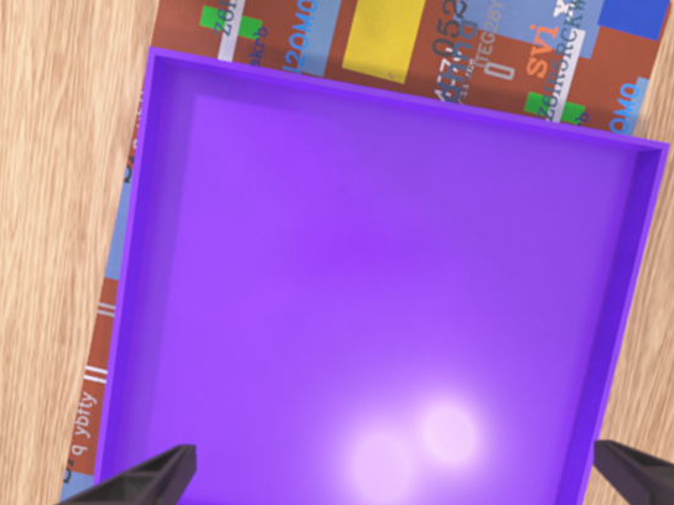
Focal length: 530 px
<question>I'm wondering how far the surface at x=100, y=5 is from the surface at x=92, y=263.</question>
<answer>Close to 0.144 meters.</answer>
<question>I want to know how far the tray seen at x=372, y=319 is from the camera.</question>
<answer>It's roughly 0.315 meters from the lens.</answer>
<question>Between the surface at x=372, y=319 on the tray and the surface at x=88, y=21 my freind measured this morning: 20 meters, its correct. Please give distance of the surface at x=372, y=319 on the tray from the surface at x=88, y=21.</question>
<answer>About 0.232 meters, going by the photo. Is 20 meters a typo?</answer>
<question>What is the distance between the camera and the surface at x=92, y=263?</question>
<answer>0.317 meters, roughly.</answer>
